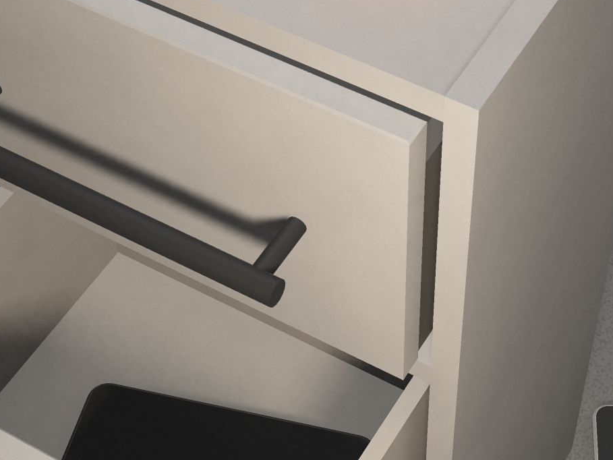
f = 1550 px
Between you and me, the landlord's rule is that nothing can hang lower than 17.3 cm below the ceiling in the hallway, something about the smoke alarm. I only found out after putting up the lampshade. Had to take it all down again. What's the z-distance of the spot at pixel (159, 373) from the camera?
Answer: 79.5 cm
